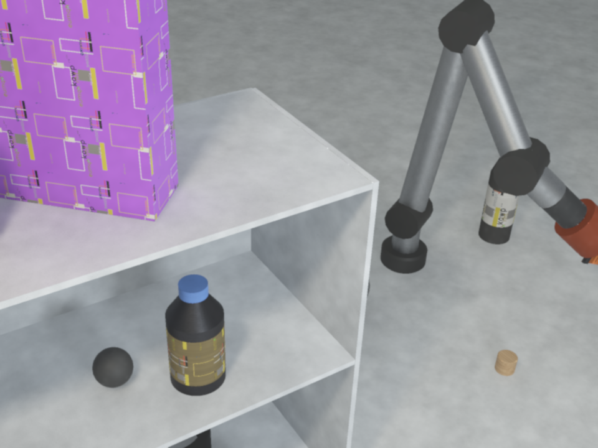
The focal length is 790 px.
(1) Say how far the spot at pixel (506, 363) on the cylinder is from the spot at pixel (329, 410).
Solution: roughly 349 mm
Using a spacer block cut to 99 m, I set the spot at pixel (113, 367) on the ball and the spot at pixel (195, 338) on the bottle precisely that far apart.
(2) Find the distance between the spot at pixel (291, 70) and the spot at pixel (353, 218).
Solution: Just about 1400 mm.
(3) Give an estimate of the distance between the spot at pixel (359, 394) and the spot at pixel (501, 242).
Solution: I get 491 mm.
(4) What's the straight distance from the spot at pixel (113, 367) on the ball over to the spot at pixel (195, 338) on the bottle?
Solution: Roughly 99 mm. The 99 m figure must have the wrong number or unit.
